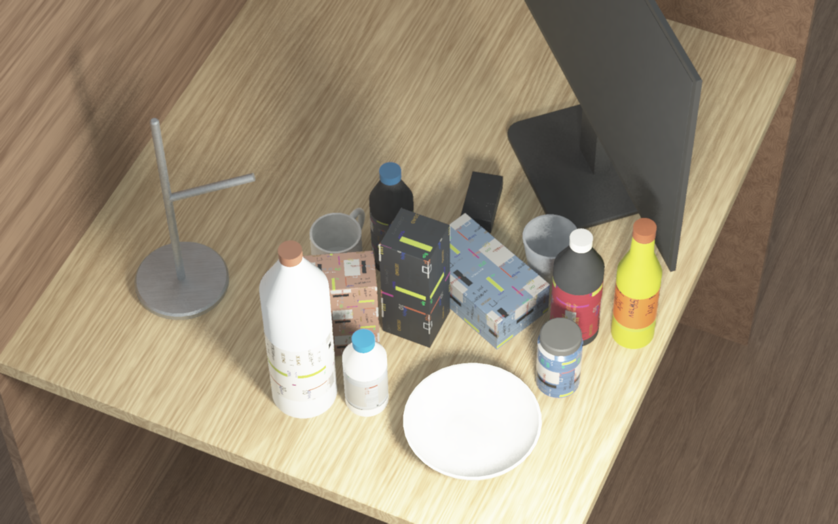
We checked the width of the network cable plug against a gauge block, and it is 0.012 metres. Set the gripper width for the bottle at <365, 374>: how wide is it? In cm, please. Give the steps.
Distance ≈ 269.0 cm
Edges: (343, 373), (387, 371)
Apparent span = sqrt((387 - 343)^2 + (373 - 371)^2) = 44 px
Focal length ≈ 2050 px
Real span = distance * apparent span / focal length = 269.0 * 44 / 2050 = 5.8 cm
